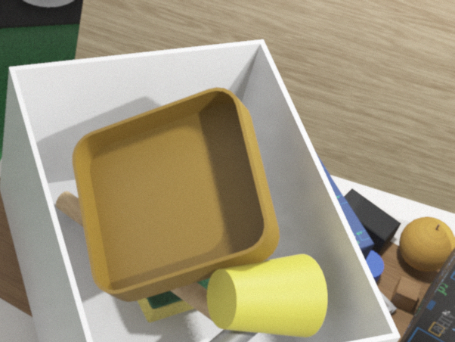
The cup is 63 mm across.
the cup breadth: 63 mm
